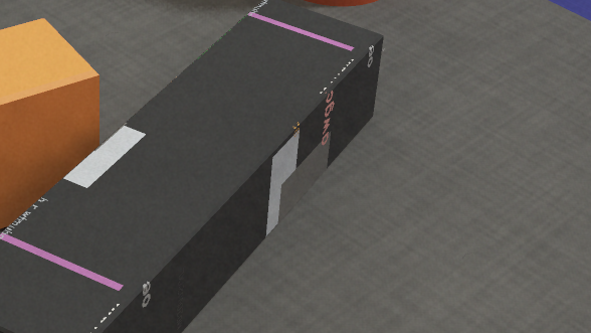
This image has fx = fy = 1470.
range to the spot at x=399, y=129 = 0.518 metres
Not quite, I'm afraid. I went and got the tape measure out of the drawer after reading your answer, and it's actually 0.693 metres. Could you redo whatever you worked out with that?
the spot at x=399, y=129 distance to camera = 0.693 metres
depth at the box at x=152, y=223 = 0.551 metres
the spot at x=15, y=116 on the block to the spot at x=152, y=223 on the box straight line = 0.077 metres
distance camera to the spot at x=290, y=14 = 0.677 metres
